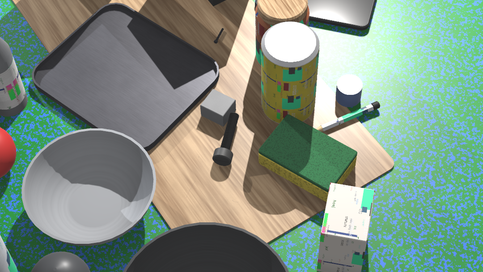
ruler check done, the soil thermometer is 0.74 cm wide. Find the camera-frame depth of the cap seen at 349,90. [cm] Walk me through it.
Real size ≈ 3.0 cm
Opposite edges: (336, 88), (361, 92)
Apparent size = √((361 − 336)² + (92 − 88)²) = 25 px
Focal length ≈ 940 px
Depth = focal length × real size ÷ apparent size = 940 × 3.0 ÷ 25 = 112.8 cm
